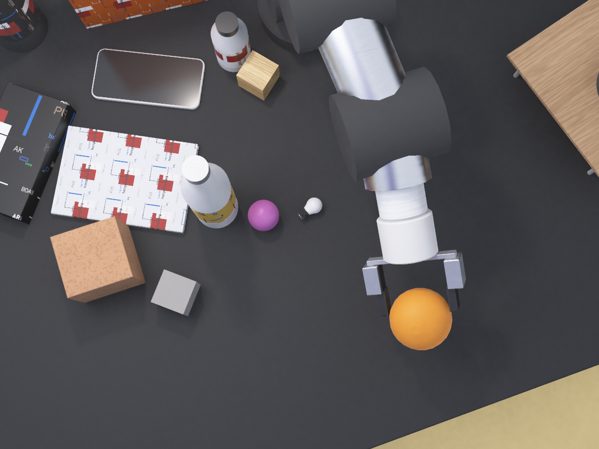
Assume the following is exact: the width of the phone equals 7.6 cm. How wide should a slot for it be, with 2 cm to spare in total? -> 9.6 cm.
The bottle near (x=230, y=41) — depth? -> Around 106 cm.
